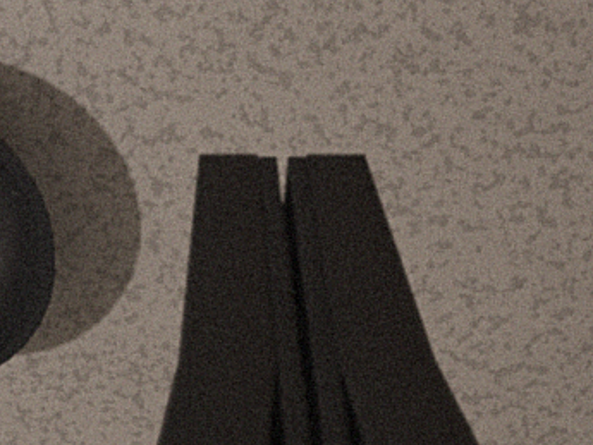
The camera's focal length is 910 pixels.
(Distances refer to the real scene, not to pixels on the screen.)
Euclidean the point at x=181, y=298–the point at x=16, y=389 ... 5.9 centimeters
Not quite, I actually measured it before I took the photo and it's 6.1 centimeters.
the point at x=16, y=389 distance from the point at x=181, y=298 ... 6.1 centimeters
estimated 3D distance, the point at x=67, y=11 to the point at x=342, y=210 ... 14.9 centimeters
